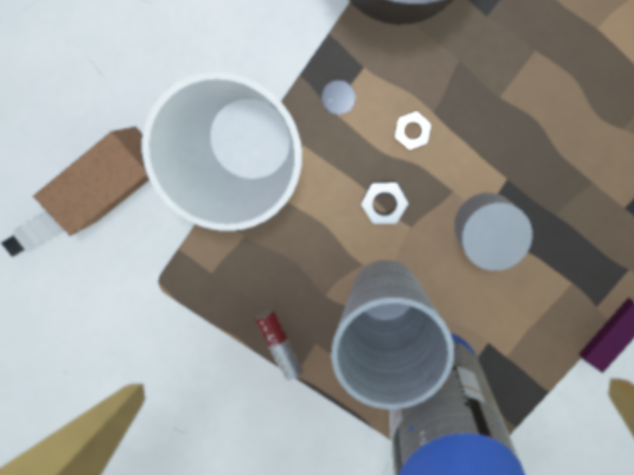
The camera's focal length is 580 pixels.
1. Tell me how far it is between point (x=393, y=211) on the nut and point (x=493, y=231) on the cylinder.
In the real scene, point (x=393, y=211) on the nut and point (x=493, y=231) on the cylinder are separated by 0.066 m, point to point.
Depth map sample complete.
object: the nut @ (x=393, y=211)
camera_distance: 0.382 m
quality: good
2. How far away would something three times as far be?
Going by the figure you gave, it's 1.146 m.
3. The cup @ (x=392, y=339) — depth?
The cup @ (x=392, y=339) has a depth from the camera of 0.383 m.
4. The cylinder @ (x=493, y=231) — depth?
The depth of the cylinder @ (x=493, y=231) is 0.355 m.
